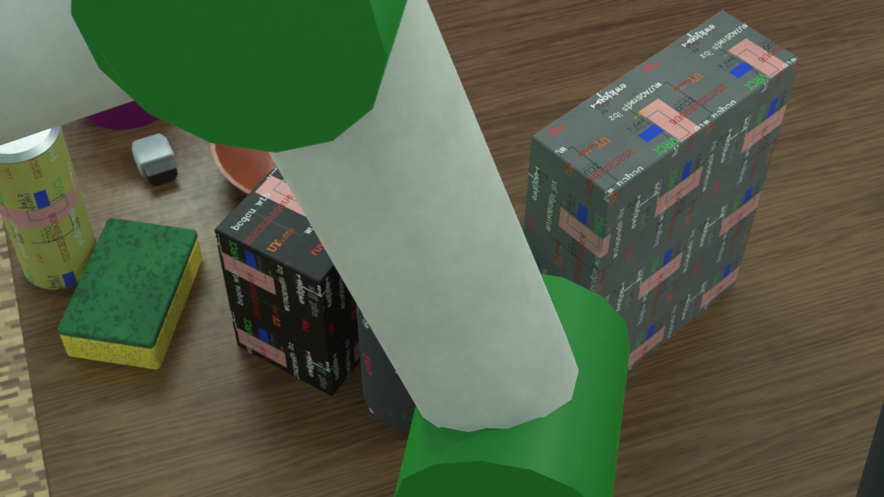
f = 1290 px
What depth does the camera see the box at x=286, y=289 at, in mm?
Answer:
768 mm
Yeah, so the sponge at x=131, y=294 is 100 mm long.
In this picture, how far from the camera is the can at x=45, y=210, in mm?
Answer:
804 mm
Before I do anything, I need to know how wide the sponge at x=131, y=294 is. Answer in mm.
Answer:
68 mm
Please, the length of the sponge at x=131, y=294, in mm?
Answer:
100 mm
